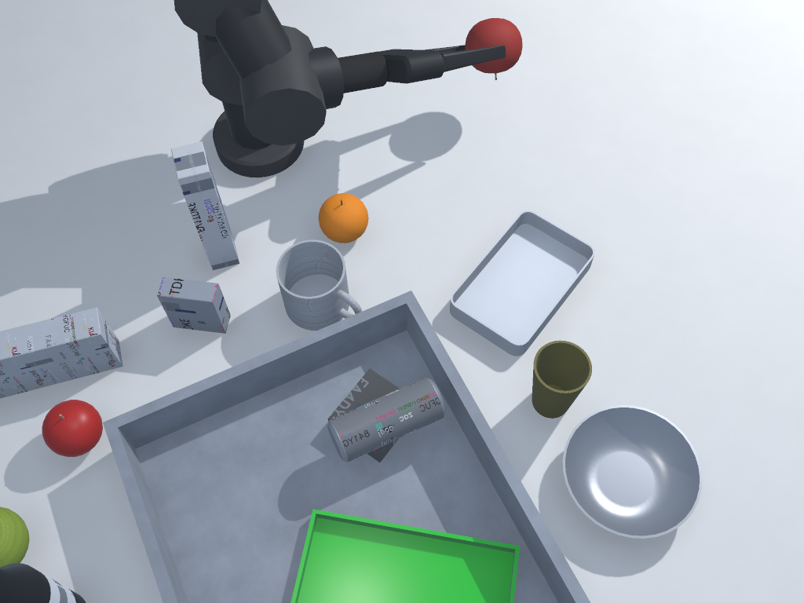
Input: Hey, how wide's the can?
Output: Approximately 5.2 cm
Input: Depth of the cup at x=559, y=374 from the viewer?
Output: Approximately 106.8 cm
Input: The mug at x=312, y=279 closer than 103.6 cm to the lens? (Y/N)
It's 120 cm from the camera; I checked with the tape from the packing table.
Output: N
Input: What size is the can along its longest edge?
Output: Approximately 13.9 cm
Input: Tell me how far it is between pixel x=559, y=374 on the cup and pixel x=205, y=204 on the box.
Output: Approximately 49.9 cm
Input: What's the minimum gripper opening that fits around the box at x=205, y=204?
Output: Approximately 4.1 cm
